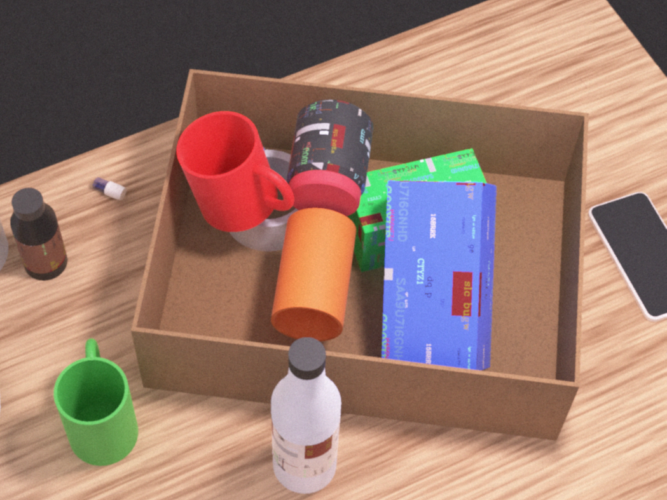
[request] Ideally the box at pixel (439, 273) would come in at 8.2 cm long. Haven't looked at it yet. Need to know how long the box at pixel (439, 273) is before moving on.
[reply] 16.9 cm
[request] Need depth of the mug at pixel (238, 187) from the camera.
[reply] 128.9 cm
